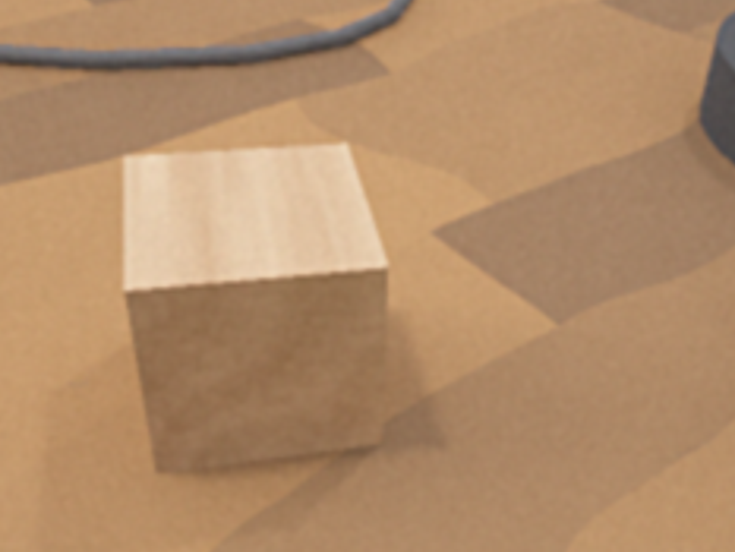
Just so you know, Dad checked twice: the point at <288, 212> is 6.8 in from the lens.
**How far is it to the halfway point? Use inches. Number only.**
3.4

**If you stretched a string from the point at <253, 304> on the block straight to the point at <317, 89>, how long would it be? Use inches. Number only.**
6.1

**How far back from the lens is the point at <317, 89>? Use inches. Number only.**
11.9

